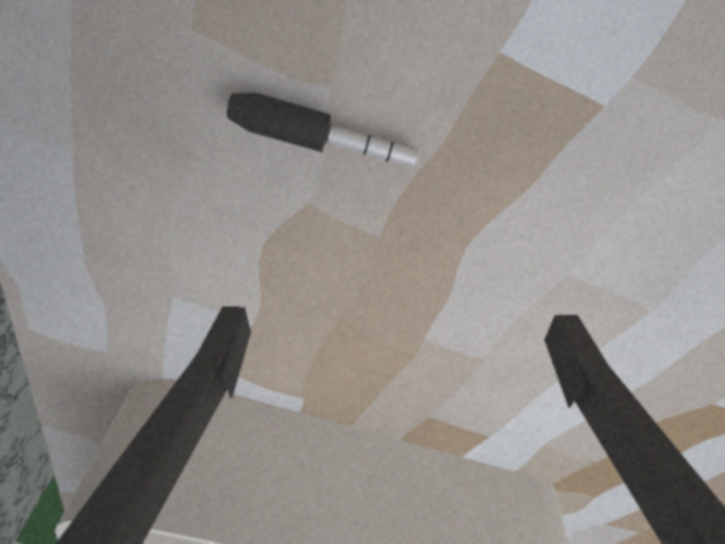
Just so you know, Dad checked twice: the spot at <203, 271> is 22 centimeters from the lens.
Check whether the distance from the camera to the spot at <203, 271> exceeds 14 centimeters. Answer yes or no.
Yes

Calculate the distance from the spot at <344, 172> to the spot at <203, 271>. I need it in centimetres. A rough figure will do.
9

